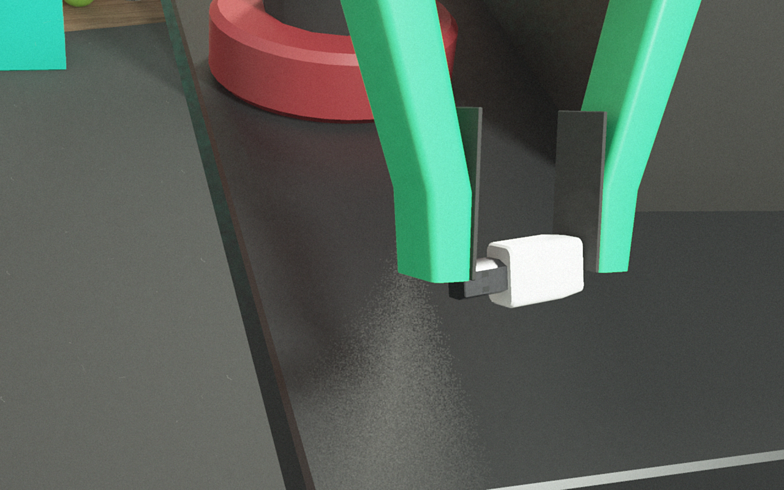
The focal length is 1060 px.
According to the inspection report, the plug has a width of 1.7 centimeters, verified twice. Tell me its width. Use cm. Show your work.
Physical size ≈ 1.7 cm, as given
Answer: 1.7 cm
